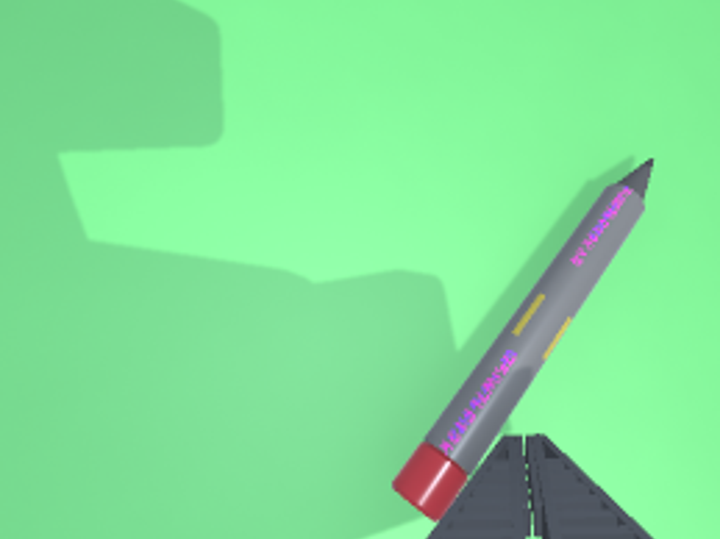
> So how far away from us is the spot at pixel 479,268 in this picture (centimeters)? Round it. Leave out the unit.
15
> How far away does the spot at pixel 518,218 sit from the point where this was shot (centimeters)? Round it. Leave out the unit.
15
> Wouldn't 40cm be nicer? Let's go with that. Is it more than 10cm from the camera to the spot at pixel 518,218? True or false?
True.
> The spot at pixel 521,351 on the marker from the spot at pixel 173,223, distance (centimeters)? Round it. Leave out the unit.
9
